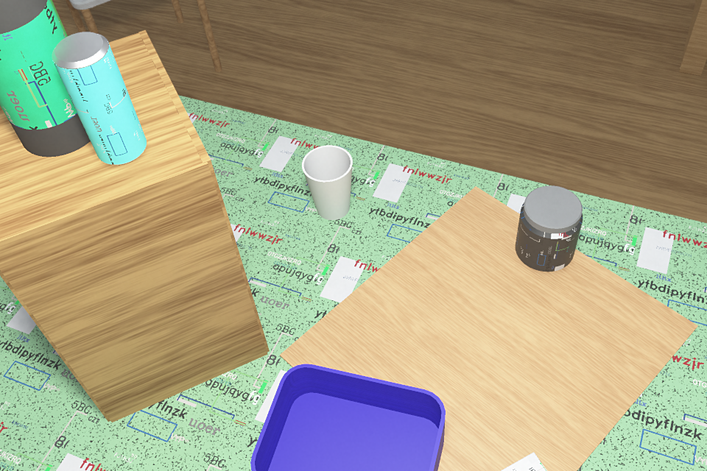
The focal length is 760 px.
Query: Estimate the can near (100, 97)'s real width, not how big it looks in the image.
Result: 5.2 centimetres
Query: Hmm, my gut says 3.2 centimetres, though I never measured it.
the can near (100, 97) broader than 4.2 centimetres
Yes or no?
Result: Yes
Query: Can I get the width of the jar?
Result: 8.5 centimetres
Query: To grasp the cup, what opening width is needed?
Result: 6.7 centimetres
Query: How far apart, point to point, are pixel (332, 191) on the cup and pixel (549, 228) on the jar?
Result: 33.1 centimetres
